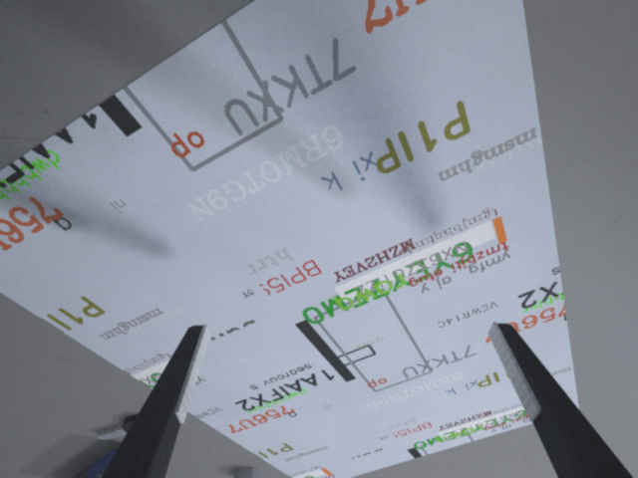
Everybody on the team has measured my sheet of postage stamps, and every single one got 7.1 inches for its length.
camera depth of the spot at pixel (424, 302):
6.5 inches.
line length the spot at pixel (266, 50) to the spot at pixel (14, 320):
6.2 inches.
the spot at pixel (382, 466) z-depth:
10.7 inches.
